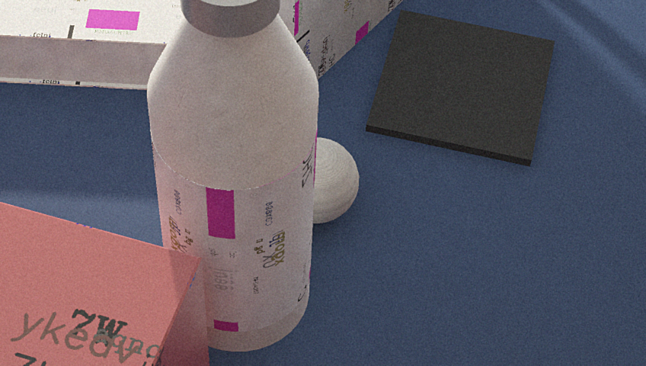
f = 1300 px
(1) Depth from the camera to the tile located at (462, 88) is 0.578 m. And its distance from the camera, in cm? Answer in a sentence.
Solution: The camera sees the tile located at (462, 88) at a depth of 57.8 cm.
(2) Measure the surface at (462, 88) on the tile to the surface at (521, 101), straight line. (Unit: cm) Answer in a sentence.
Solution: The vector from the surface at (462, 88) on the tile to the surface at (521, 101) has a length of 2.7 cm.
